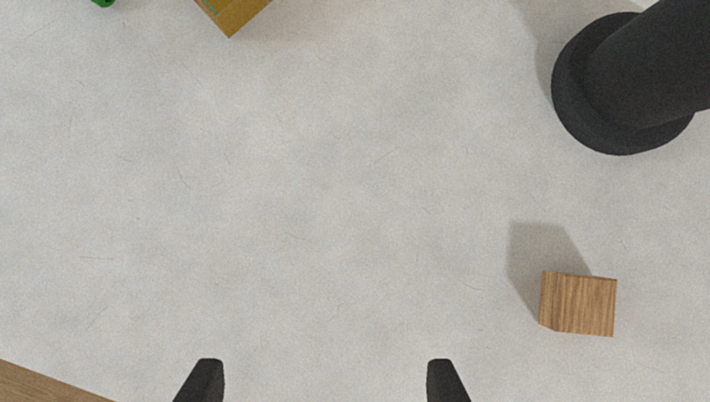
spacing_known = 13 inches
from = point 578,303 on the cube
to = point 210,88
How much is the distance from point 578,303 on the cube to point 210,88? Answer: 13 inches
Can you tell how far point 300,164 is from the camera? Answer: 18.4 inches
